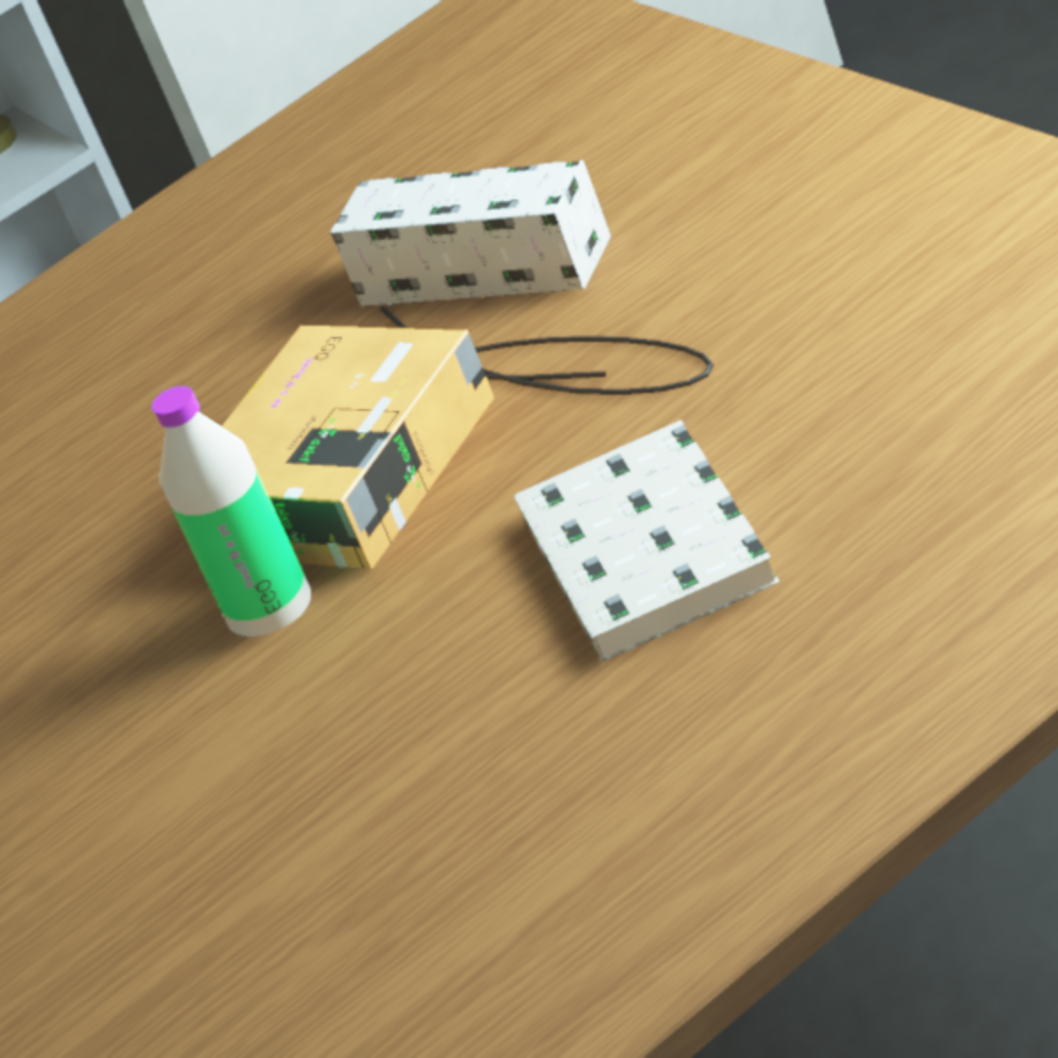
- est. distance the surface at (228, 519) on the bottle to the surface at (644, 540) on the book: 0.3 meters
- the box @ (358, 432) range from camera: 2.5 meters
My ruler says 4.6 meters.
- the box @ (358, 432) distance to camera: 4.6 meters
